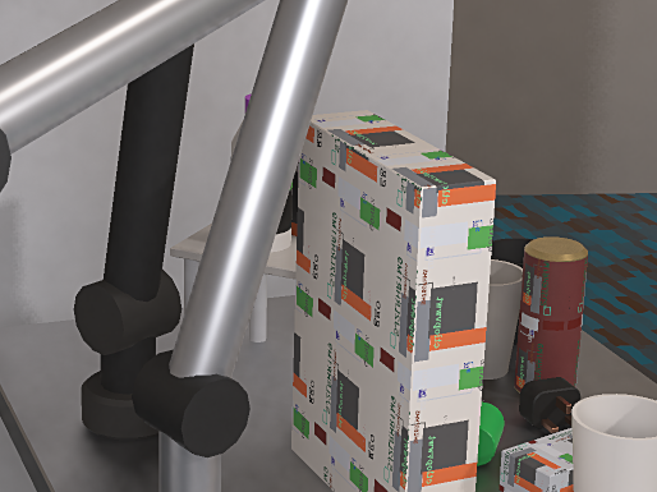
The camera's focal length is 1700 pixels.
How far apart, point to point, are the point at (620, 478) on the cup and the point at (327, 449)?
Somewhere around 9.5 in.
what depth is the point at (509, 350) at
Somewhere near 58.7 in.
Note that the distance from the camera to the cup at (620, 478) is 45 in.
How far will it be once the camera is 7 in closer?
That would be 38 in.
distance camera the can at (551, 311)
55.9 in from the camera.
